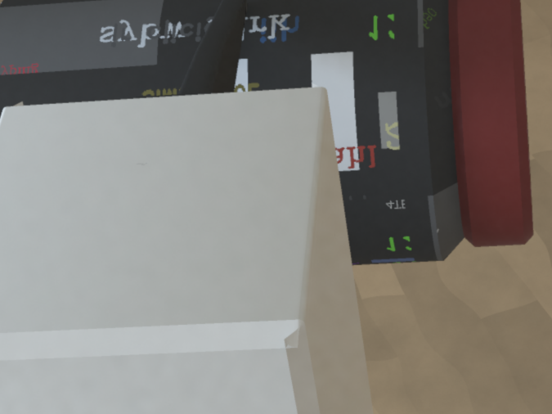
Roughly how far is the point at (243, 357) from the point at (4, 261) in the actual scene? 1.7 in
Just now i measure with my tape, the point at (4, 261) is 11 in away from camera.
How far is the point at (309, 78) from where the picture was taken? Depth: 15 in.
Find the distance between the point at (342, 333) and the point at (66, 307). Straight line: 2.3 in.
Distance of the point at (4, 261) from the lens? It's 11 in.
